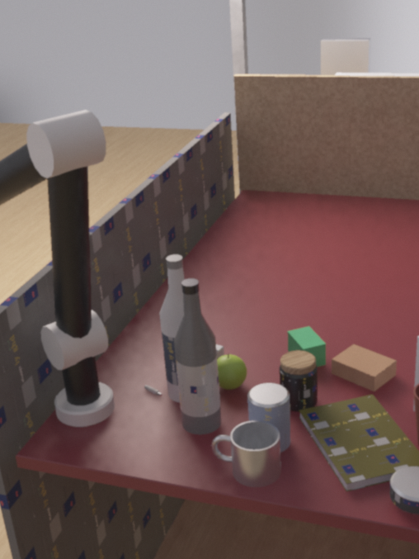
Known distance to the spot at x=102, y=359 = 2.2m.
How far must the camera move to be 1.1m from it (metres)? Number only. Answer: 1.1
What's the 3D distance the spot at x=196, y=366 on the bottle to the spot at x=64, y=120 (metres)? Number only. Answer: 0.6
